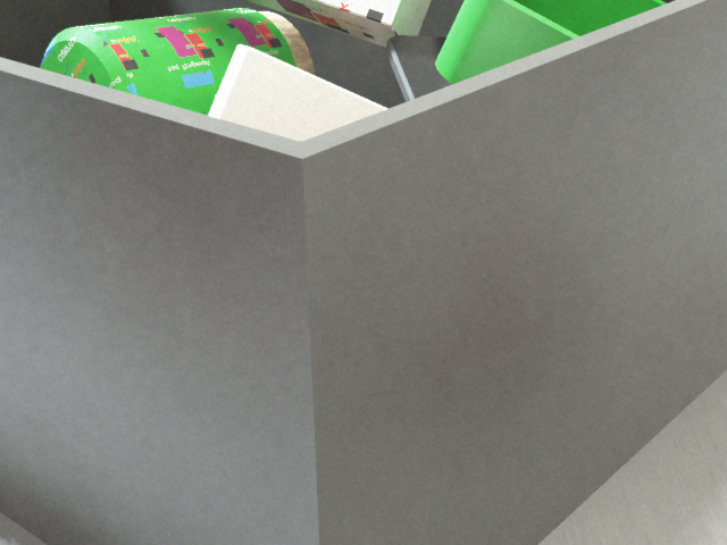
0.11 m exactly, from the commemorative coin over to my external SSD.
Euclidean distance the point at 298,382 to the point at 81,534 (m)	0.14
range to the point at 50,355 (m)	0.34
